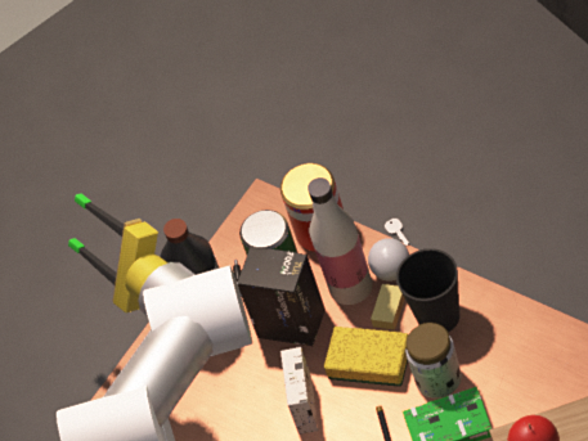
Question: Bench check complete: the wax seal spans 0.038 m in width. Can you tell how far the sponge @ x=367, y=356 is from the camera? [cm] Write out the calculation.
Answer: Real size ≈ 7.3 cm
Endpoints: (364, 383), (369, 329)
Size in pixels = sqrt((369 - 364)^2 + (383 - 329)^2) = 54 px
Focal length ≈ 2980 px
Depth = focal length * real size / size in pixels = 2980 * 7.3 / 54 = 402.9 cm
